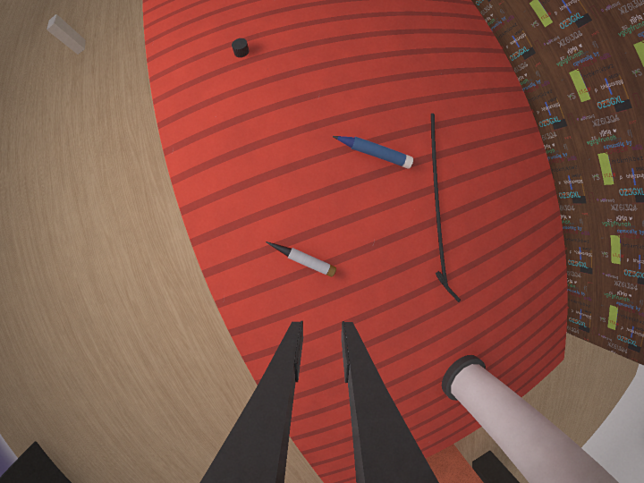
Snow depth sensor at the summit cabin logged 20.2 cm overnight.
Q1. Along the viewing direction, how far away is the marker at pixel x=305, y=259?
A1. Close to 33.5 cm.

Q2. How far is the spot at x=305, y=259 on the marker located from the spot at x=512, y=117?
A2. Close to 46.5 cm.

